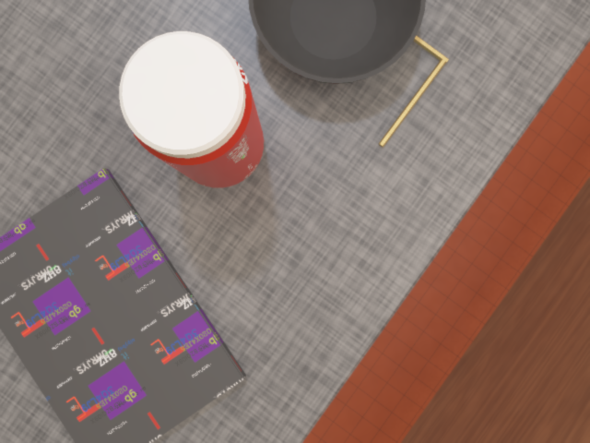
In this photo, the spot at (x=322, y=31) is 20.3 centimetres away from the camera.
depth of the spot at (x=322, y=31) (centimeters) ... 20.3
